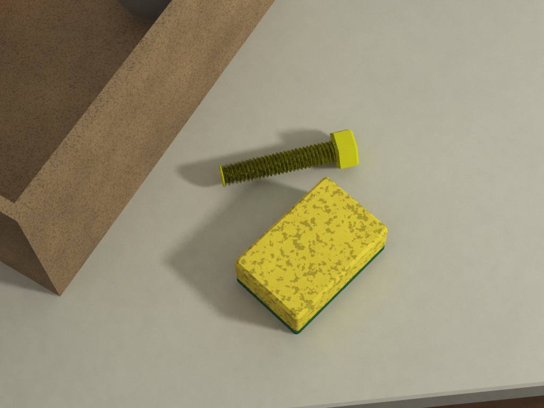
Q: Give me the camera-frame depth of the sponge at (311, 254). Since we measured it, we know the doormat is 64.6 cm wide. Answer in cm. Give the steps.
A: Actual span ~ 6.2 cm
Edge pixels: (278, 220), (345, 287)
Span in pixels = sqrt((345 - 278)**2 + (287 - 220)**2) = 95 px
Focal length ~ 1040 px
Distance = focal length * actual span / span in pixels = 1040 * 6.2 / 95 = 67.9 cm
